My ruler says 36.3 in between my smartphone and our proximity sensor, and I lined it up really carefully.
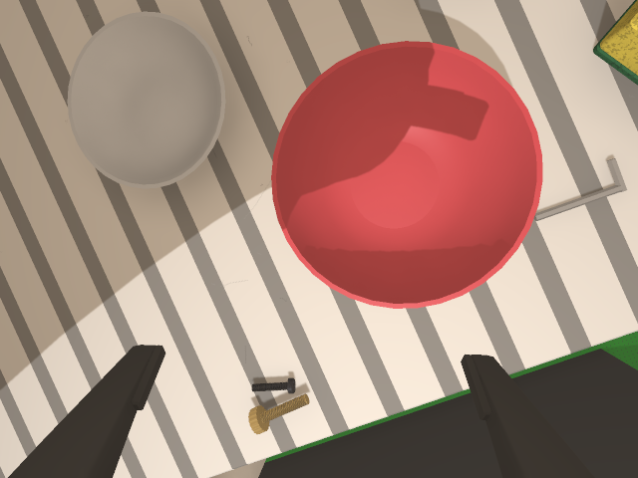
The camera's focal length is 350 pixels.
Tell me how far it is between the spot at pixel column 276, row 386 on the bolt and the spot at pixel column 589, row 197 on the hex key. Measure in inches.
10.2
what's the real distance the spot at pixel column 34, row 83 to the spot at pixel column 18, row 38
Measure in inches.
1.5
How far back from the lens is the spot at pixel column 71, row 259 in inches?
11.8
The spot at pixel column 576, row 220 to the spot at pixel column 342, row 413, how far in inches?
8.6
